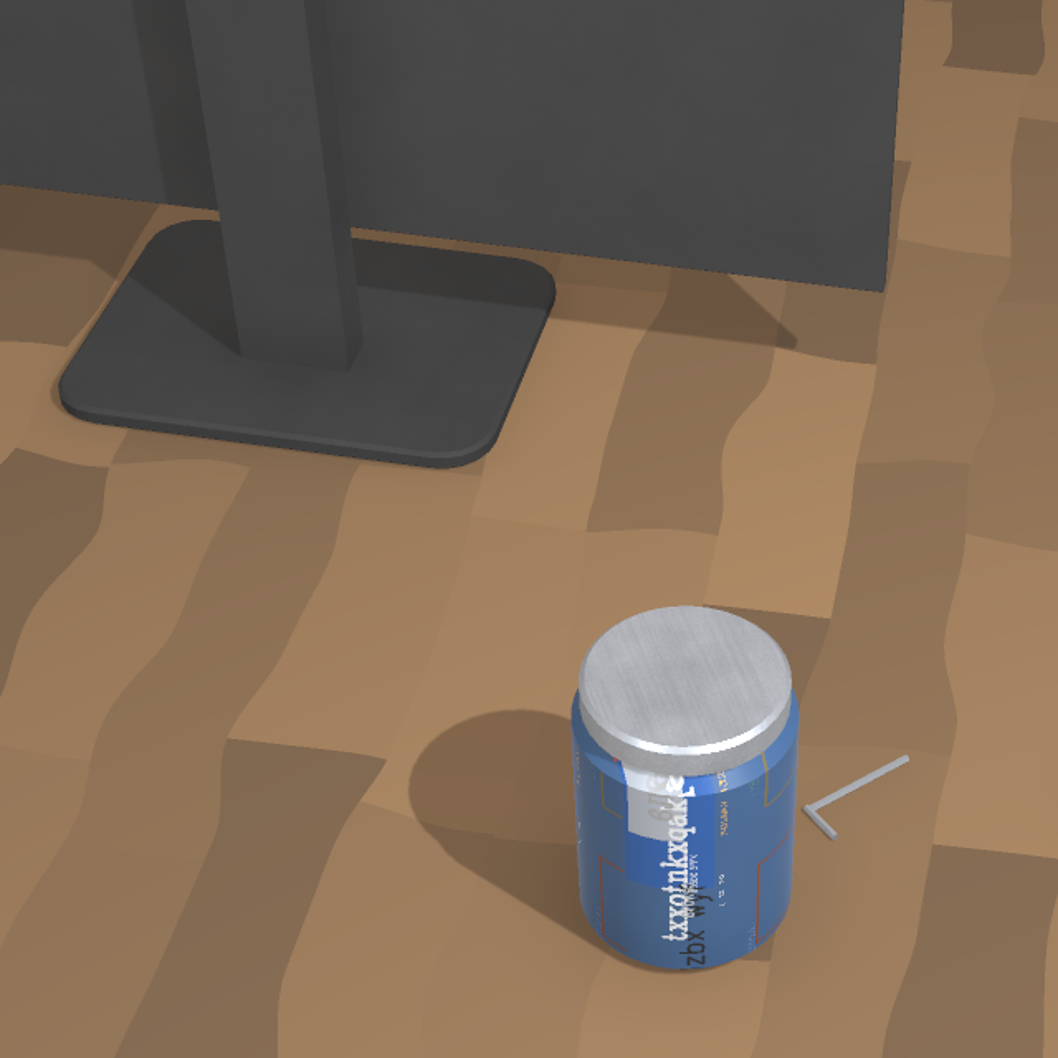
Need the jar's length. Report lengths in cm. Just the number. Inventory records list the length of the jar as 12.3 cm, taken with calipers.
12.3
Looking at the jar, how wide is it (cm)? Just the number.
7.2
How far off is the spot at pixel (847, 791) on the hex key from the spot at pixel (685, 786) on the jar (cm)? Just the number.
13.7
